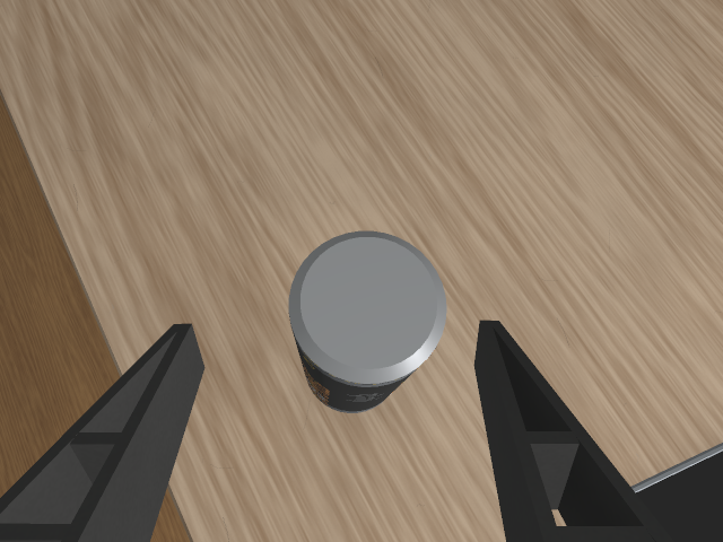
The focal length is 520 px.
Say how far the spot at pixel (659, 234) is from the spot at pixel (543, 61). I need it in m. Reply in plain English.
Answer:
The distance from the spot at pixel (659, 234) to the spot at pixel (543, 61) is 0.148 m.
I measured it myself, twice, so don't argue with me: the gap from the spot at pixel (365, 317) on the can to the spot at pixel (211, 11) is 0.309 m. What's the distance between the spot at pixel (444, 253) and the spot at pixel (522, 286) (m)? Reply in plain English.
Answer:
A string stretched from the spot at pixel (444, 253) to the spot at pixel (522, 286) would measure 0.051 m.
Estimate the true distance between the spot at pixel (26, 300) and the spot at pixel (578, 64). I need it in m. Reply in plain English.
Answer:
The direct distance between the spot at pixel (26, 300) and the spot at pixel (578, 64) works out to 0.991 m.
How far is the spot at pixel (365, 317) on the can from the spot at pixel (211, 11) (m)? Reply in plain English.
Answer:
The distance from the spot at pixel (365, 317) on the can to the spot at pixel (211, 11) is 0.309 m.
